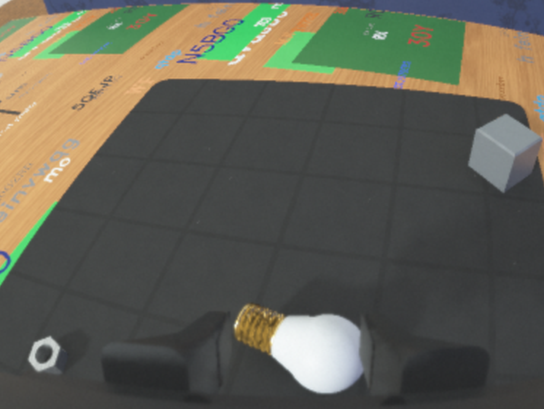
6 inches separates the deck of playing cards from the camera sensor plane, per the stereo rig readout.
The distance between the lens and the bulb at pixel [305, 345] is 5.6 inches.
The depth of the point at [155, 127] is 11.7 inches.
